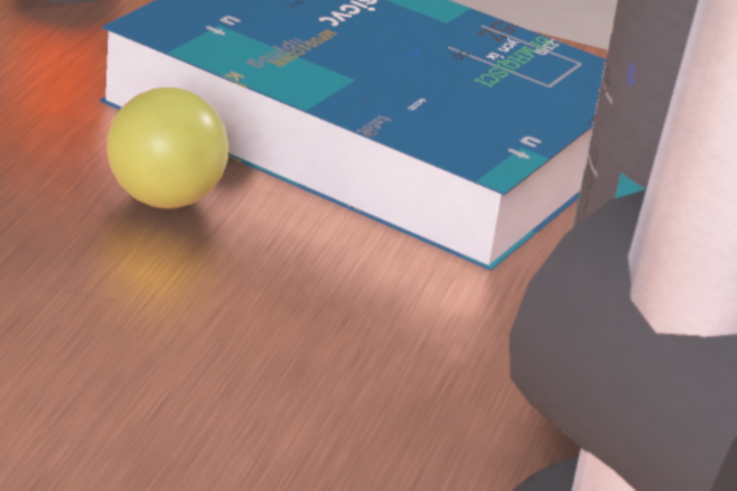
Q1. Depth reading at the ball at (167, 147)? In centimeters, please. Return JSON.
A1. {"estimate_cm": 70.2}

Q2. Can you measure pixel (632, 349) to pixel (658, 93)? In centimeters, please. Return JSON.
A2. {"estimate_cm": 12}

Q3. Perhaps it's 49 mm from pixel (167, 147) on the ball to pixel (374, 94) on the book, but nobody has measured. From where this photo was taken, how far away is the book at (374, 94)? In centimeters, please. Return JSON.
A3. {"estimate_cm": 75.3}

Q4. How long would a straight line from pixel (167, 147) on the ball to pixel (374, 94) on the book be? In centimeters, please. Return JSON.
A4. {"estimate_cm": 9}

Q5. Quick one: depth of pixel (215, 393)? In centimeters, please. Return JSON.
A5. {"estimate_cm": 63.9}

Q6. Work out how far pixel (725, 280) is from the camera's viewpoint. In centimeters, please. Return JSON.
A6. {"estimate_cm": 47.2}

